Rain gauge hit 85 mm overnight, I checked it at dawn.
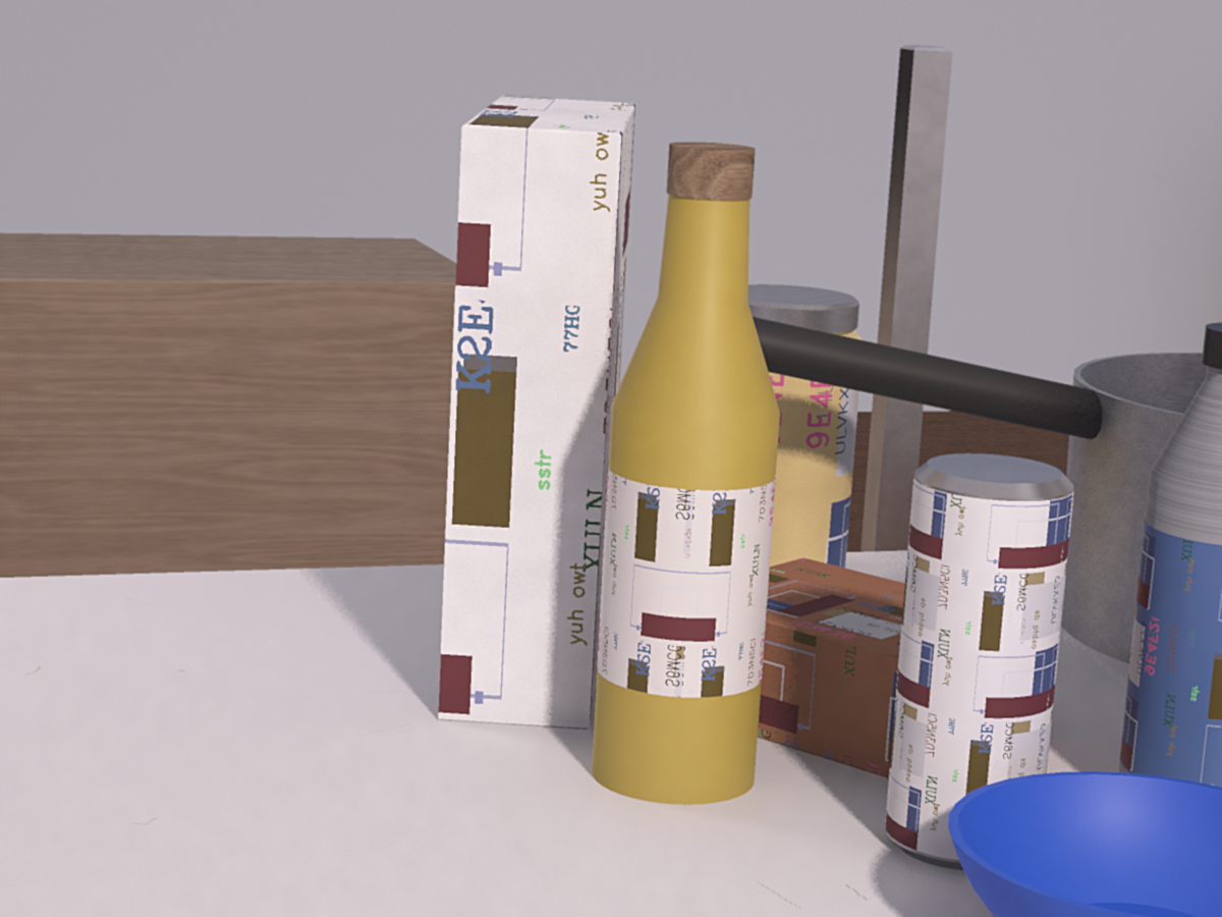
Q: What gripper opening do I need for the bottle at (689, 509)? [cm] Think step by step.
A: Distance ≈ 85.4 cm
Endpoints: (608, 467), (775, 478)
Apparent size = √((775 − 608)² + (478 − 467)²) = 167 px
Focal length ≈ 2420 px
Actual size = distance × apparent size / focal length = 85.4 × 167 / 2420 = 5.9 cm
